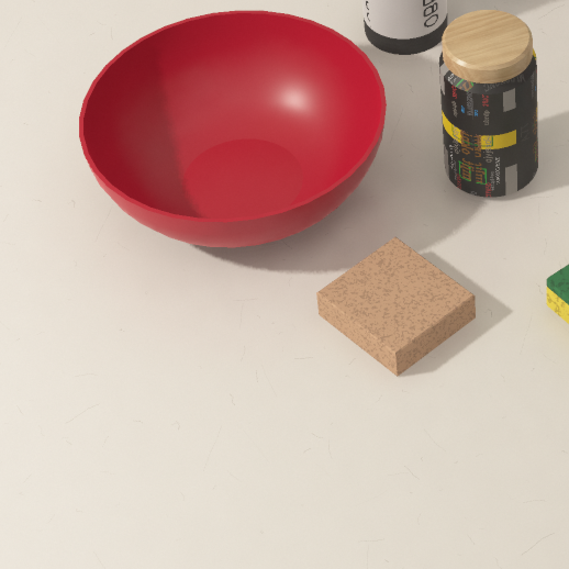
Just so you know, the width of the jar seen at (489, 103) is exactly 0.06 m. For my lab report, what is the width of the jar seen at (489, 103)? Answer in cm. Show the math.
Physical span: about 6.0 cm (as stated)
Answer: 6.0 cm
